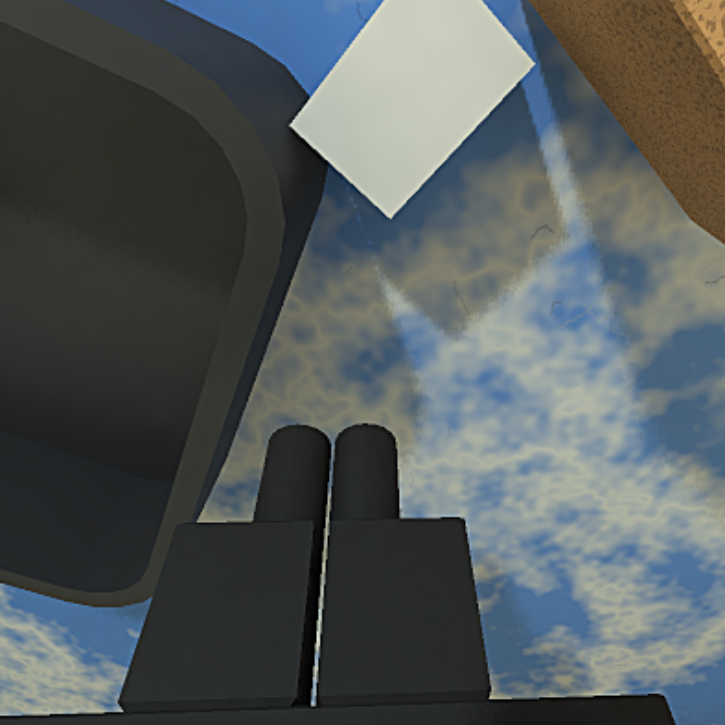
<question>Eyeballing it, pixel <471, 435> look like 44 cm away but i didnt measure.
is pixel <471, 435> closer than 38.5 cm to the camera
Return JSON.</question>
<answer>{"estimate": true}</answer>
